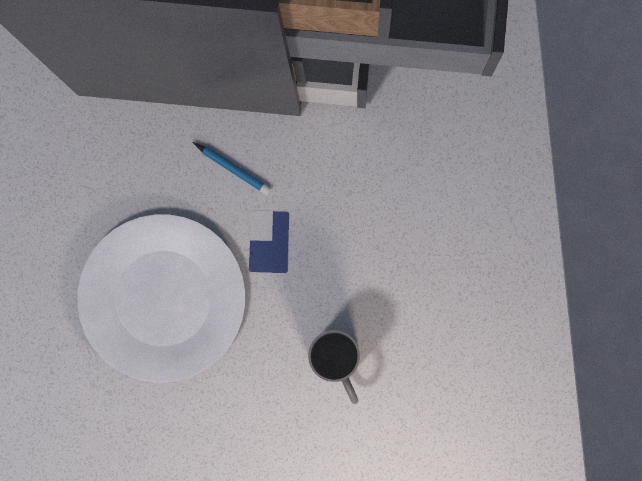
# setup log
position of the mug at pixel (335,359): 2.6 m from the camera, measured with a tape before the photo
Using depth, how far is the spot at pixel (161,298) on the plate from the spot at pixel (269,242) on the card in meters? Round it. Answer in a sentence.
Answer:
I get 0.2 m.
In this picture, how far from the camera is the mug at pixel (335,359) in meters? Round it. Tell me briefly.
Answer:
2.6 m from the camera.
